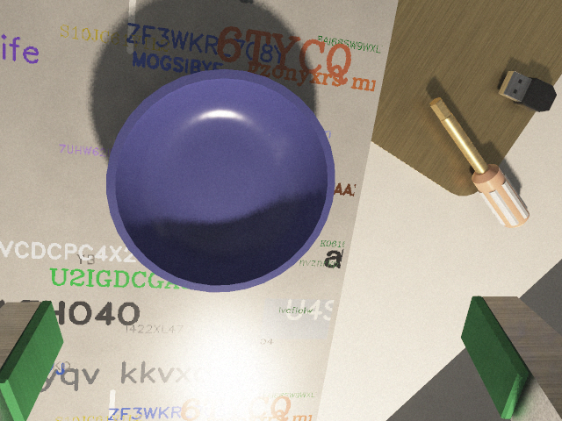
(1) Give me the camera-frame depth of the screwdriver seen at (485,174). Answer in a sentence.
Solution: The screwdriver seen at (485,174) is at a depth of 24.8cm.
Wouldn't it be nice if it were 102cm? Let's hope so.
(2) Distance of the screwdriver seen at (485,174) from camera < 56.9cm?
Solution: Yes.
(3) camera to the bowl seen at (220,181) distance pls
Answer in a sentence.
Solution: The camera sees the bowl seen at (220,181) at a depth of 18.9cm.
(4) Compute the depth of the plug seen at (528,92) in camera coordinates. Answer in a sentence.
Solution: The camera is separated from the plug seen at (528,92) by 24.5cm.
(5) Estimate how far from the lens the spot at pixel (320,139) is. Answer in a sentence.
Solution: The distance from the camera to the spot at pixel (320,139) is 17.4cm.
